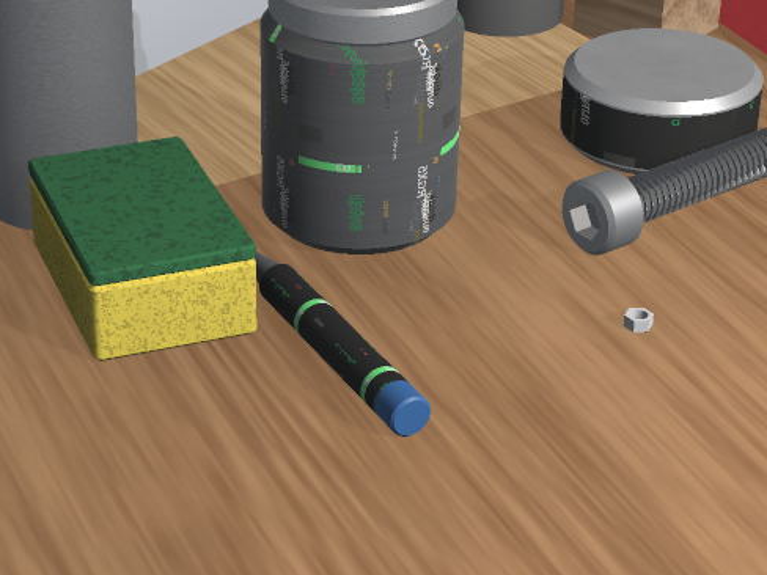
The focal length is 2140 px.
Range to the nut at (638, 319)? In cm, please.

79.9

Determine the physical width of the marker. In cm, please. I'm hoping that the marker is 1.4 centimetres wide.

1.5

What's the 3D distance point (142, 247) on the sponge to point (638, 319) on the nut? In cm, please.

18.7

